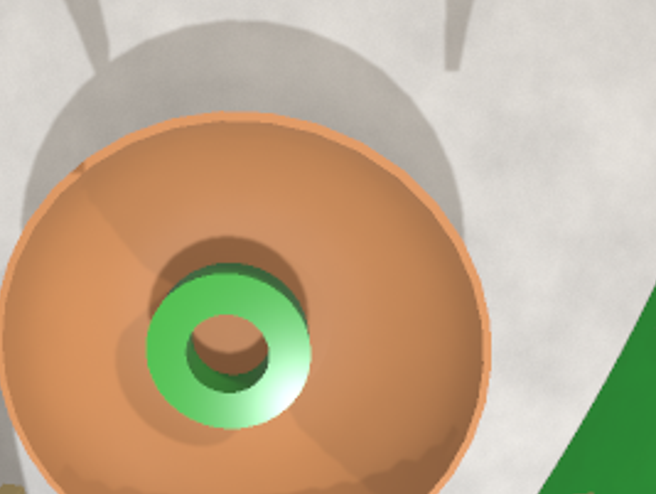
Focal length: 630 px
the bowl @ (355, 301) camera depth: 25 cm
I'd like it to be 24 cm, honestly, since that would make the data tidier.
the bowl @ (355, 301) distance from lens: 25 cm
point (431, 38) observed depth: 24 cm
